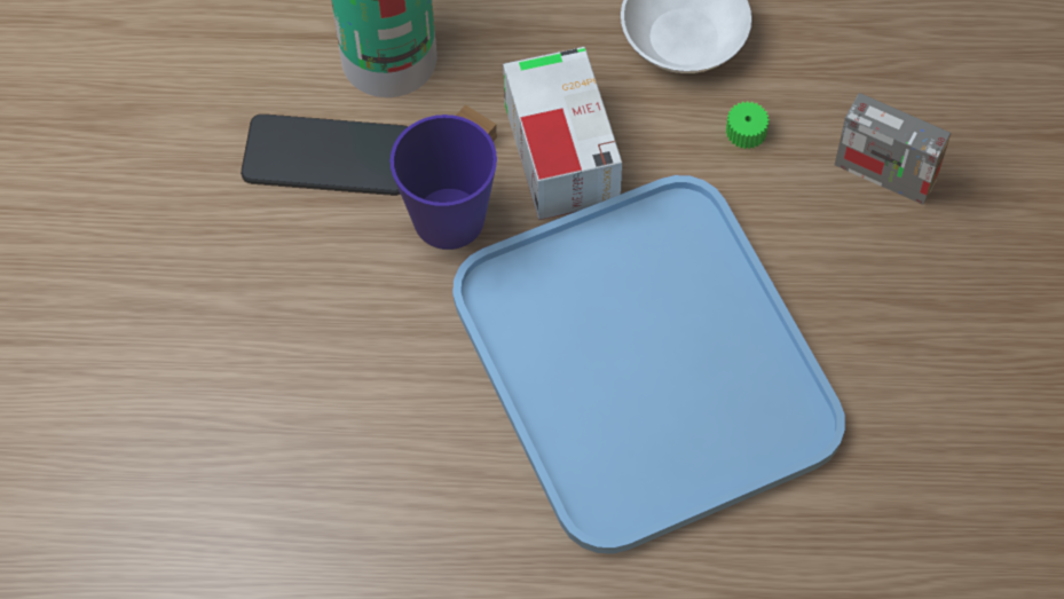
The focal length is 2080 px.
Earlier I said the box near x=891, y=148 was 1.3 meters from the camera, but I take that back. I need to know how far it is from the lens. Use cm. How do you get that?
Physical span ~ 9.1 cm
Edge pixels: (843, 127), (940, 170)
Span in the image = sqrt((940 - 843)**2 + (170 - 127)**2) = 106 px
Depth = focal length * physical span / span in the image = 2080 * 9.1 / 106 = 178.6 cm
